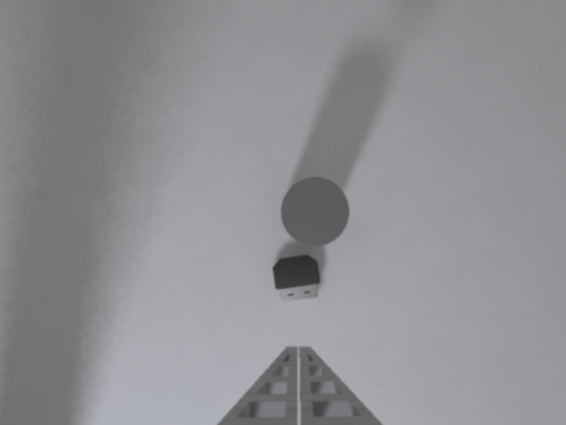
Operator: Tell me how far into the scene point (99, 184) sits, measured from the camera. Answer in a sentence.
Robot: Its depth is about 22.6 centimetres.
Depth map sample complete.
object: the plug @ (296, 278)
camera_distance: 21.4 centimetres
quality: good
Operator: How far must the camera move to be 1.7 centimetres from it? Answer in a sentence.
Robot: That comes to 19.7 centimetres.
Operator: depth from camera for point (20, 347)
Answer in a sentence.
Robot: The camera is 22.4 centimetres from point (20, 347).
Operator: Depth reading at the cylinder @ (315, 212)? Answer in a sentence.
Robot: That's 16.5 centimetres.
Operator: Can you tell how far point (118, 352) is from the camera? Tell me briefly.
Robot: 22.4 centimetres from the camera.
